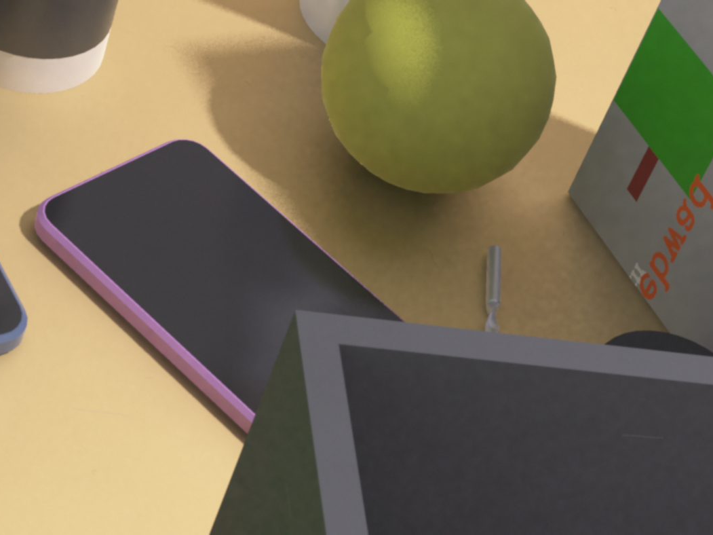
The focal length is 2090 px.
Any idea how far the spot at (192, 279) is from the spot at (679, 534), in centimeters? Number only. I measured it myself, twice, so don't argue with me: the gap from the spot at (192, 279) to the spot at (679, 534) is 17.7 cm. 17.7
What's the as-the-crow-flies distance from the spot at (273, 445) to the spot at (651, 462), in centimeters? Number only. 10.1
